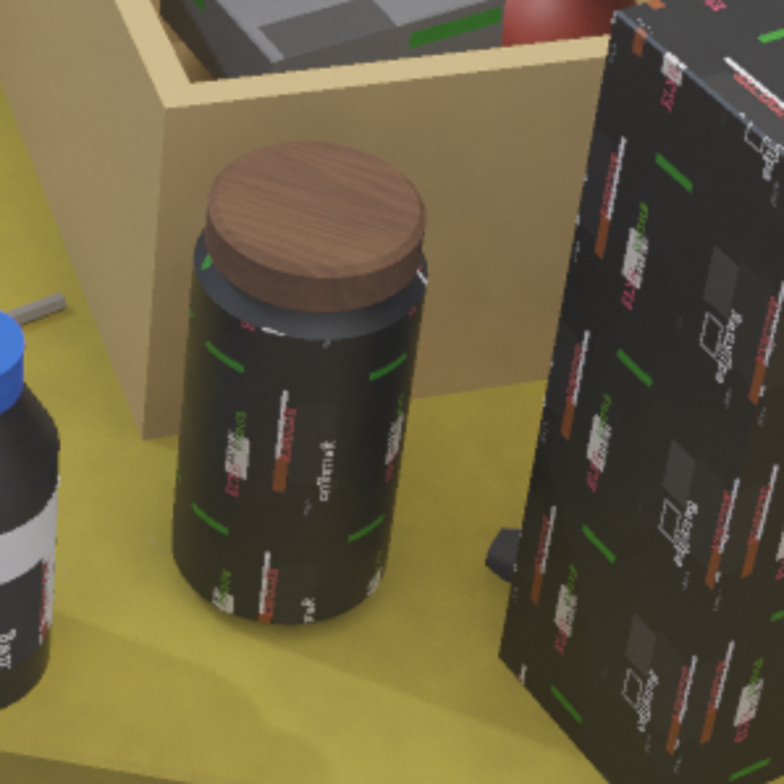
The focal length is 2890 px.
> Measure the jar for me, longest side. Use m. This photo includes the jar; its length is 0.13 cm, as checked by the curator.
Roughly 0.133 m. The 0.13 cm figure must have the wrong number or unit.
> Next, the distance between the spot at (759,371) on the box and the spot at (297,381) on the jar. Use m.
roughly 0.132 m
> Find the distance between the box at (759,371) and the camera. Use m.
roughly 0.647 m
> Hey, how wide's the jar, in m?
roughly 0.059 m
